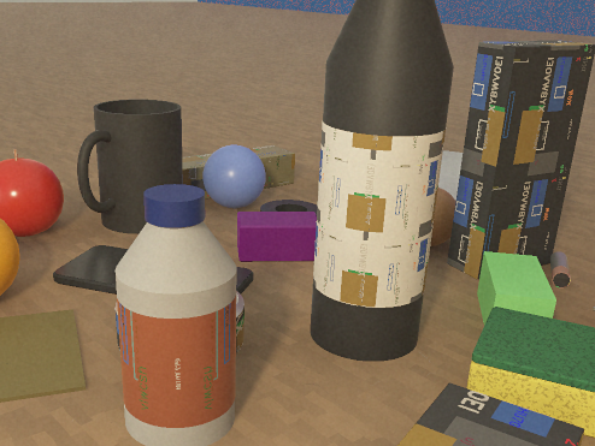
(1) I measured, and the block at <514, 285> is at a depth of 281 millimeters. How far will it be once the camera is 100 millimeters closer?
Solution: 181 millimeters
